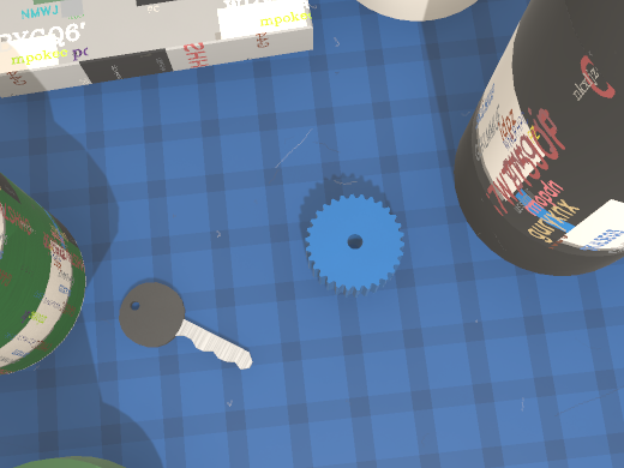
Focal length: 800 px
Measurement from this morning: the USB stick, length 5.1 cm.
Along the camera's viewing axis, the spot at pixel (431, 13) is 35.6 cm out.
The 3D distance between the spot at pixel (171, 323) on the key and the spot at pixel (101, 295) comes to 3.3 cm.
